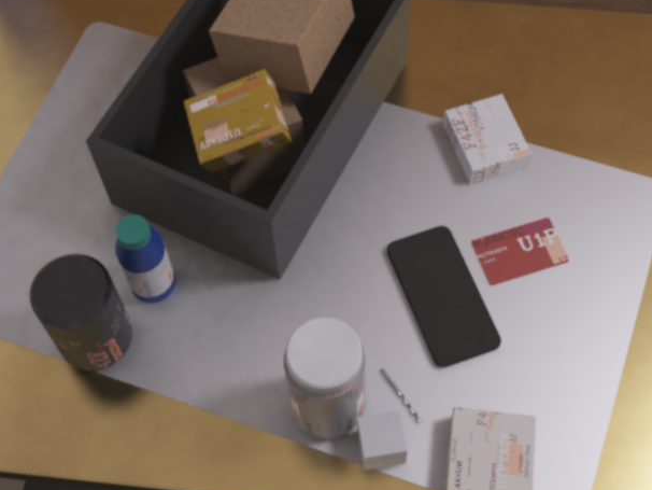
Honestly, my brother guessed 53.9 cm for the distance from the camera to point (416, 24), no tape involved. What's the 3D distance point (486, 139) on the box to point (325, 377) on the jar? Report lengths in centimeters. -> 35.7 cm
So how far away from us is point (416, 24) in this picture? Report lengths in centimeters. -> 124.9 cm
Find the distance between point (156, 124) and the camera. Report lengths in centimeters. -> 115.3 cm
